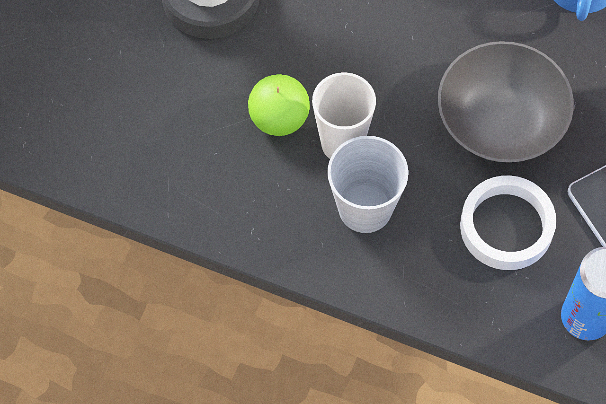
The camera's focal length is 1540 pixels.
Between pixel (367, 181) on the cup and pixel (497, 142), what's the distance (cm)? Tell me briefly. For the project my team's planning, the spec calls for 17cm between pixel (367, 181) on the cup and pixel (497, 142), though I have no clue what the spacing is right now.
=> I get 15cm.
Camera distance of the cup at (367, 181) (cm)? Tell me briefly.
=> Roughly 164cm.
